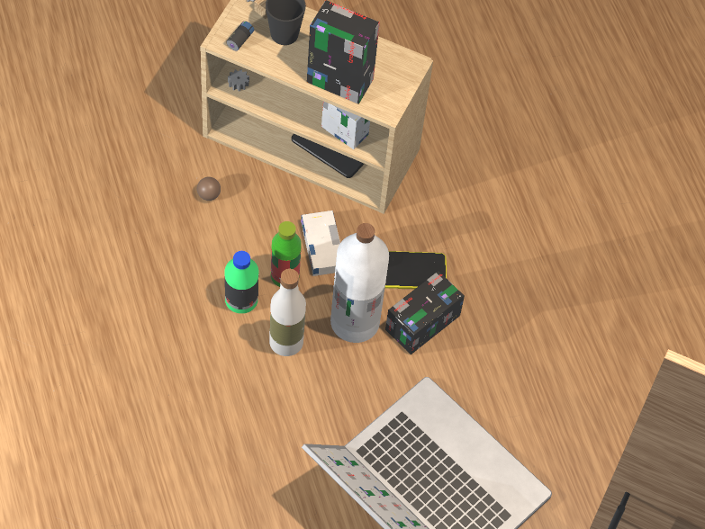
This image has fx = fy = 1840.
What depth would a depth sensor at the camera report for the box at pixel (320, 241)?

3.34 m

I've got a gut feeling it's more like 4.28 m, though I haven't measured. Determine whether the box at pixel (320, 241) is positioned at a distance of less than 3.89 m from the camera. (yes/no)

yes

